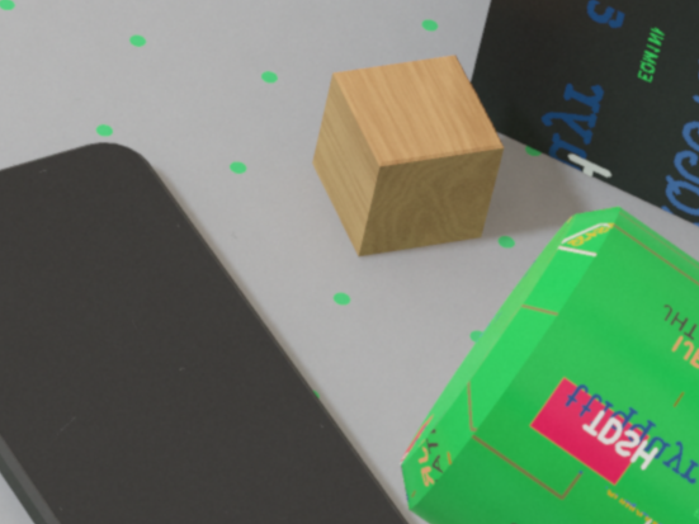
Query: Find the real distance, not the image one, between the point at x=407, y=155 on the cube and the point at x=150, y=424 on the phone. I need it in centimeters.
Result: 9.3
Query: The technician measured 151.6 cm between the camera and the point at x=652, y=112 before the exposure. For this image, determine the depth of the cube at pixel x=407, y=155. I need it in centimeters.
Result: 148.7
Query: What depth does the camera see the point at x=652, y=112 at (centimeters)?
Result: 151.6
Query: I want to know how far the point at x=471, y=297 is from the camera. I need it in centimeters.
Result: 150.3
